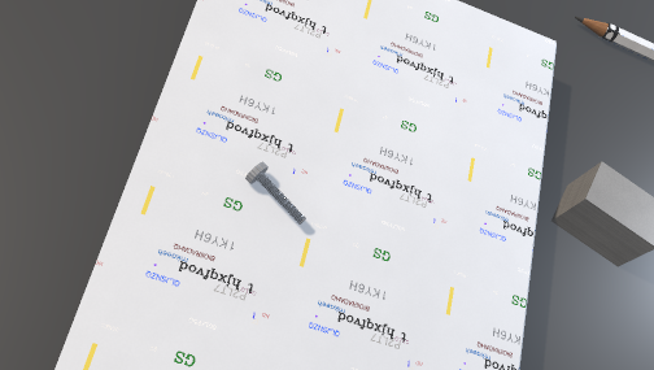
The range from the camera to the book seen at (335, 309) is 0.284 m.
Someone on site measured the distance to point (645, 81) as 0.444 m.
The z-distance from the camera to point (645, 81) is 0.444 m.
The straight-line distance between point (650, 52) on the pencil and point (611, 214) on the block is 0.136 m.
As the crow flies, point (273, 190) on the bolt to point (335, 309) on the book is 0.054 m.
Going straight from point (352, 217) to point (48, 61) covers 0.15 m.
